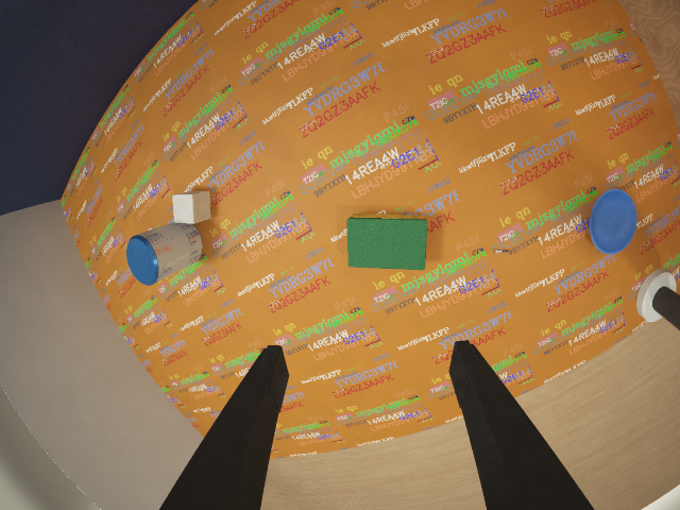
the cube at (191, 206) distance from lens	38 centimeters
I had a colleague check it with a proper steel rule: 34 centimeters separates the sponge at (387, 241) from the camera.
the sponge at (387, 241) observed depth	34 centimeters
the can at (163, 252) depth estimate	36 centimeters
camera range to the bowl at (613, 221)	28 centimeters
